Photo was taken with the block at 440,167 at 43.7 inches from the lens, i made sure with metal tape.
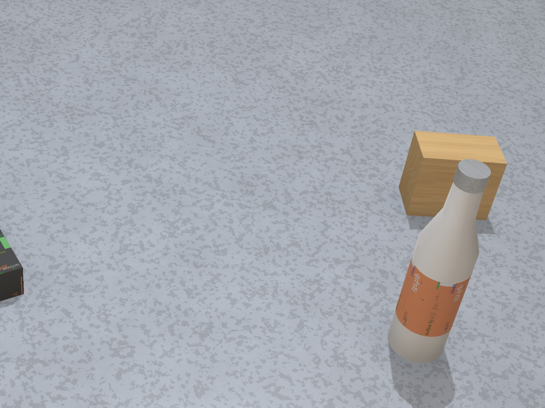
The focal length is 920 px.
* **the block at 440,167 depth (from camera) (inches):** 43.7
